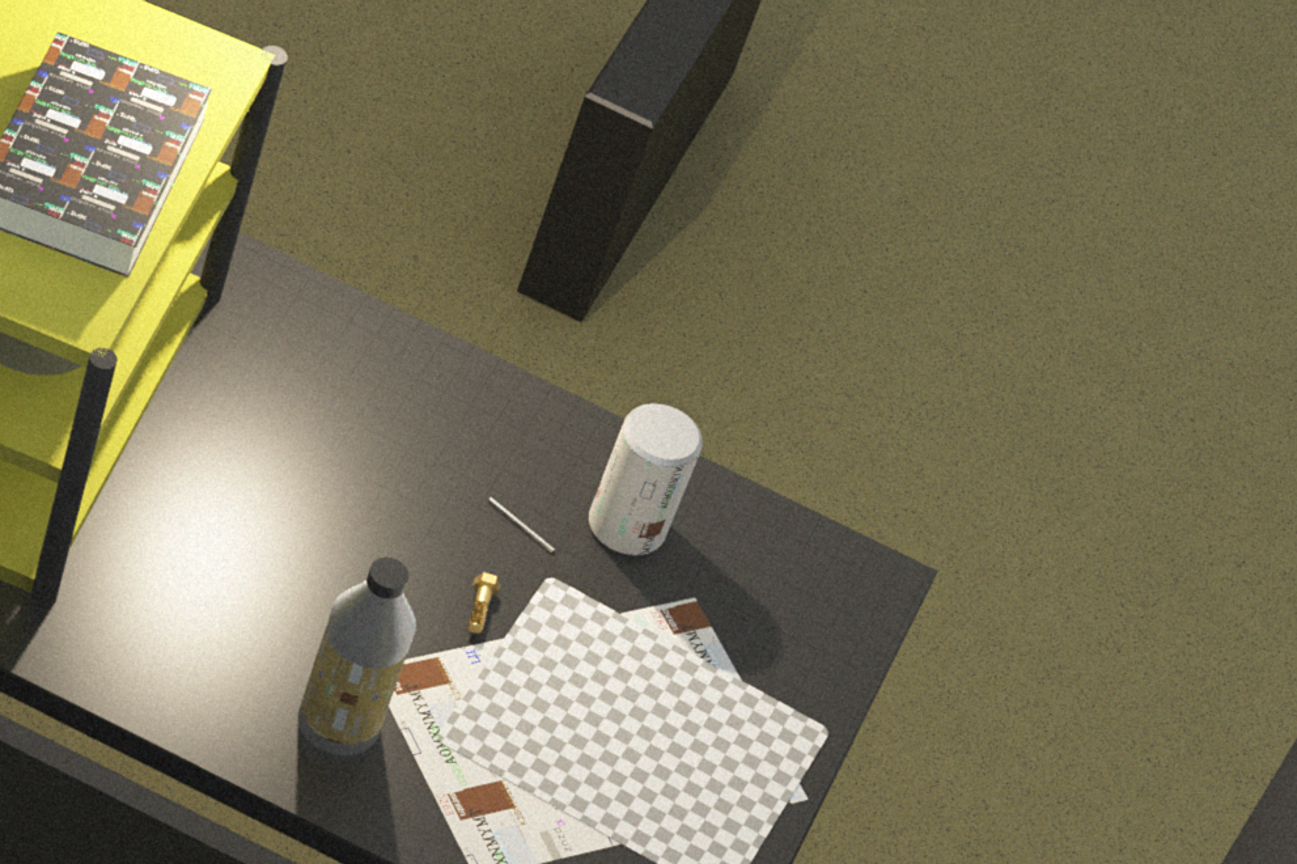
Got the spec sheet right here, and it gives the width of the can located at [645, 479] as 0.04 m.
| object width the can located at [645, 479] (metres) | 0.04 |
